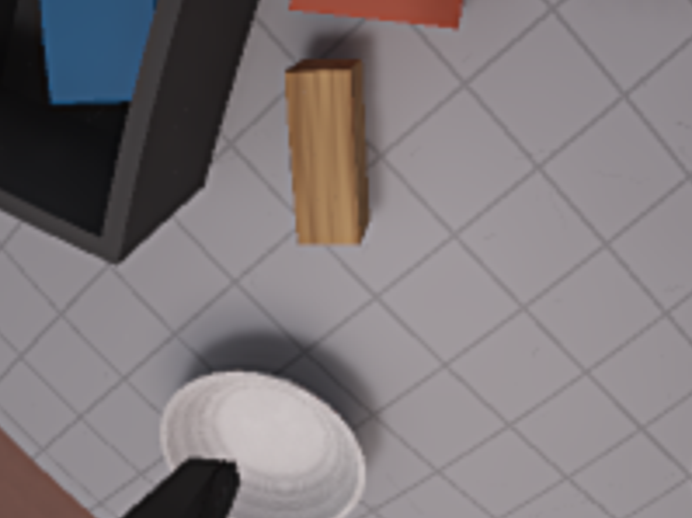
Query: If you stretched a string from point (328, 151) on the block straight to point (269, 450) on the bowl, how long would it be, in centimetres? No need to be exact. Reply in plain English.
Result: About 16 centimetres apart.
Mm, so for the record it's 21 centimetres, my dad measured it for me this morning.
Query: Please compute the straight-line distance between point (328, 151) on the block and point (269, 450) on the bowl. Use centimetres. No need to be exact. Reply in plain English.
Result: It comes to 21 centimetres.
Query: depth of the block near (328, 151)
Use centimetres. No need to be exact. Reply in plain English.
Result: It's 34 centimetres away.
